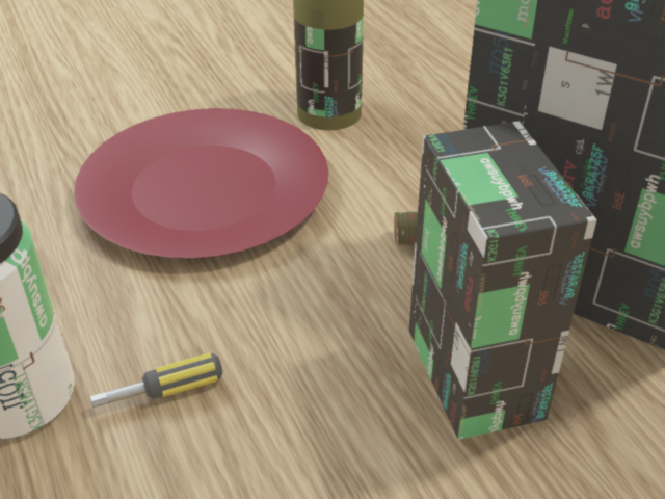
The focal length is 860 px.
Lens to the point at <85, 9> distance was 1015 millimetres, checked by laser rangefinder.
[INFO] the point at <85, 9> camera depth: 1015 millimetres.
